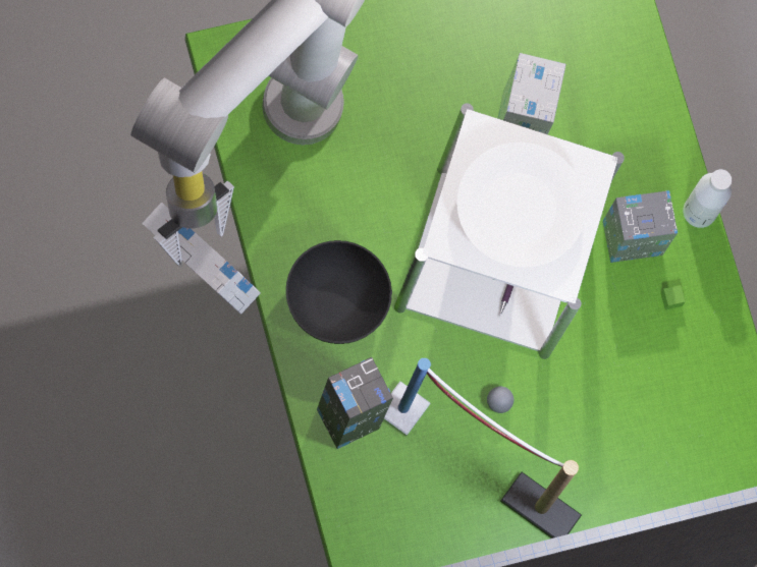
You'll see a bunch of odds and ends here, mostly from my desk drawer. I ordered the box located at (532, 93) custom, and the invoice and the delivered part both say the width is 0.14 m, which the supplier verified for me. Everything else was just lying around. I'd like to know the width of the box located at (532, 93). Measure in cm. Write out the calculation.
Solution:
True size = 14.0 cm (as stated)
Answer: 14.0 cm
